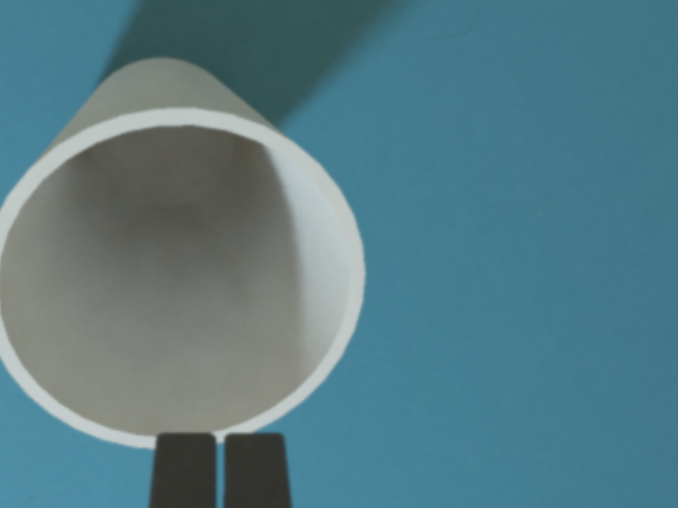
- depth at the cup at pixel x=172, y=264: 0.22 meters
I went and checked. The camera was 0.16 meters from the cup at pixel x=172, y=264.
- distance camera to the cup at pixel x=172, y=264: 0.16 meters
